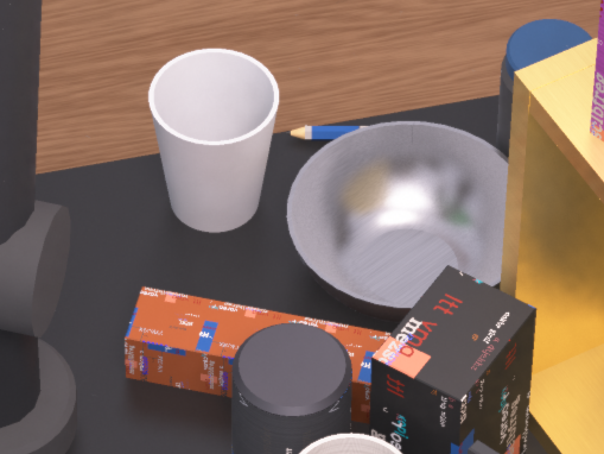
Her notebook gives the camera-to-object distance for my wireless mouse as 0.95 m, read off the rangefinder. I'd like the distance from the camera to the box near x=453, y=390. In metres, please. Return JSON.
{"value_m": 2.7}
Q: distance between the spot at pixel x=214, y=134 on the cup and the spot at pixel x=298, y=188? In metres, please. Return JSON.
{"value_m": 0.09}
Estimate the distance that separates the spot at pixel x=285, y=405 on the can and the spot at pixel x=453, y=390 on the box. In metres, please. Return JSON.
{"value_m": 0.11}
